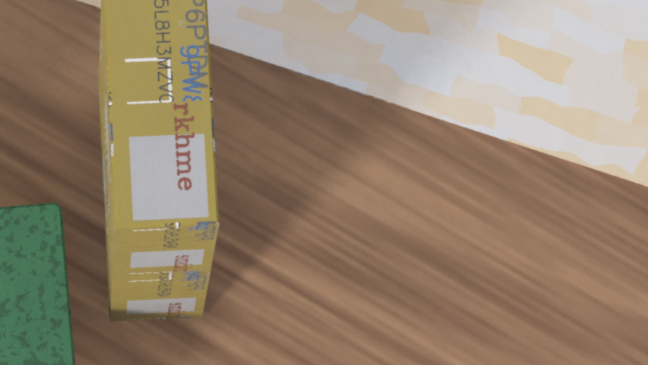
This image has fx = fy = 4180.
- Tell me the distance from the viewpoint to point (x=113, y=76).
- It's about 139 centimetres away.
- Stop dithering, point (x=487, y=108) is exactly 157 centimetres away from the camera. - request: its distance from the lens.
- Based on your figure, 157 centimetres.
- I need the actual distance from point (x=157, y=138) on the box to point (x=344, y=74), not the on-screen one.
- I get 20 centimetres.
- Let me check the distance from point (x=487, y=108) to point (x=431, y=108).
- 2 centimetres
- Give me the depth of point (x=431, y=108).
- That's 157 centimetres.
